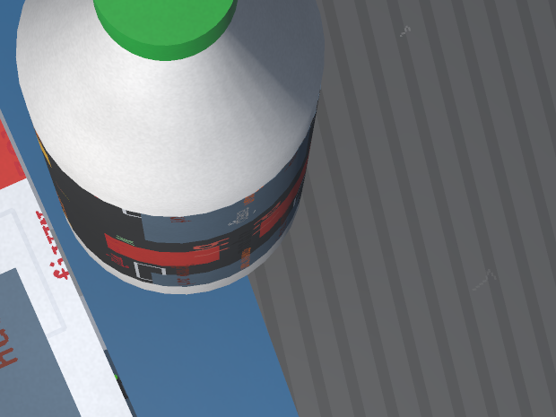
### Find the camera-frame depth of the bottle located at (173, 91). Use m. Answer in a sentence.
The distance between the lens and the bottle located at (173, 91) is 0.521 meters.

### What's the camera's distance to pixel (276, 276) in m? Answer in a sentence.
In camera coordinates, pixel (276, 276) has a depth of 0.694 meters.

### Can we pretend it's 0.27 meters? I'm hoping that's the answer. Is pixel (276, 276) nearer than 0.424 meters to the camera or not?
no

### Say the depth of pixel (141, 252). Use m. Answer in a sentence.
Pixel (141, 252) sits 0.627 meters from the camera.

